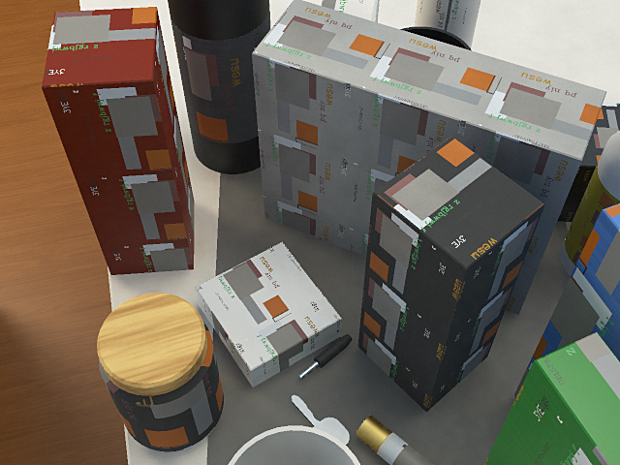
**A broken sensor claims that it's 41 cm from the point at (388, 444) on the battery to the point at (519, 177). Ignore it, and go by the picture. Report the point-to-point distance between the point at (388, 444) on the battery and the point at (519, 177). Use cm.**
19.7

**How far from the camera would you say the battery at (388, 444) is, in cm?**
53.4

